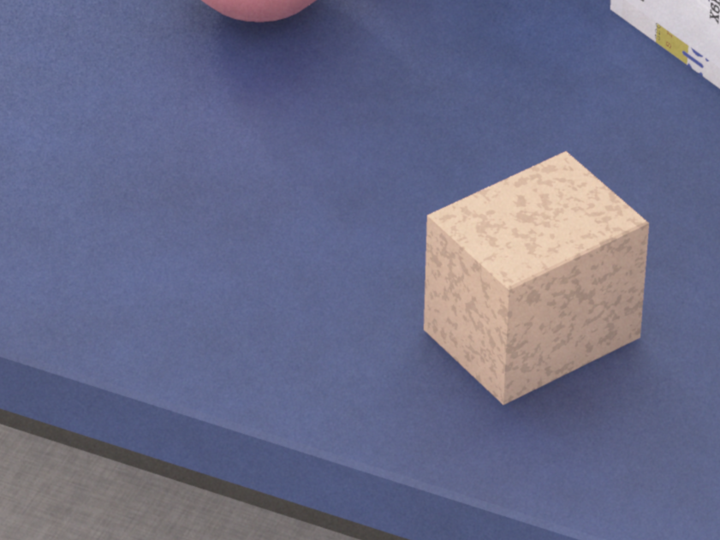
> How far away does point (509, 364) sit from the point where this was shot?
about 1.41 m
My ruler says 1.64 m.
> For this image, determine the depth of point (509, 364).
1.64 m
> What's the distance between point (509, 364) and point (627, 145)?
about 0.18 m
